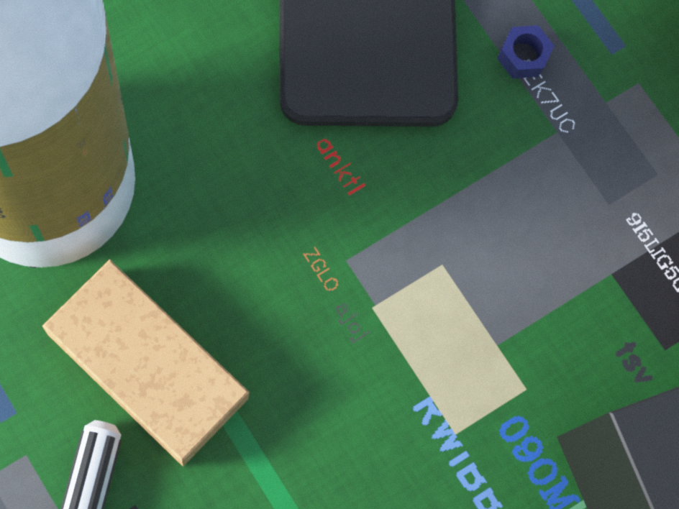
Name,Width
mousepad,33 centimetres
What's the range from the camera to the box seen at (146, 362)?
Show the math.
Real size ≈ 3.8 cm
Edge pixels: (112, 396), (180, 326)
Size in pixels = √((180 − 112)² + (396 − 326)²) = 98 px
Focal length ≈ 1330 px
Distance from the camera = focal length × real size ÷ size in pixels = 1330 × 3.8 ÷ 98 = 51.6 cm
